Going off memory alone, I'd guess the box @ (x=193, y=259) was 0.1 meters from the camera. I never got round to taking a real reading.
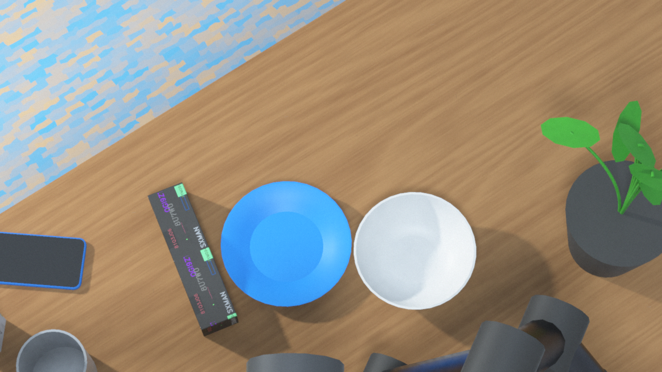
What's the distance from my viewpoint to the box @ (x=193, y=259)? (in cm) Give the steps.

True span ≈ 4.9 cm
Edge pixels: (176, 266), (210, 252)
Span in the image = √((210 - 176)² + (266 - 252)²) = 37 px
Focal length ≈ 1540 px
Depth = focal length · true span / span in the image = 1540 · 4.9 / 37 = 203.9 cm
